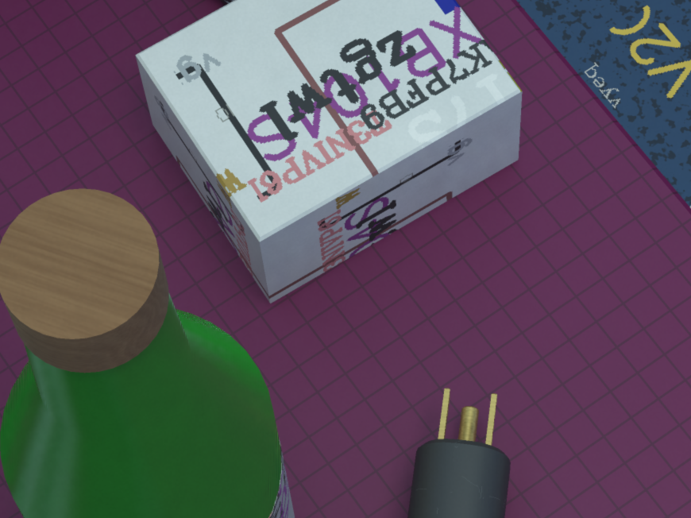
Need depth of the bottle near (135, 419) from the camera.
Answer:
48.3 centimeters.
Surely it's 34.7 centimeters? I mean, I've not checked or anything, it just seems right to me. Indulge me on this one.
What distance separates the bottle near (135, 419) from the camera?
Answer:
48.3 centimeters.
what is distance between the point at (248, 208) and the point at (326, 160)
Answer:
2.5 centimeters.
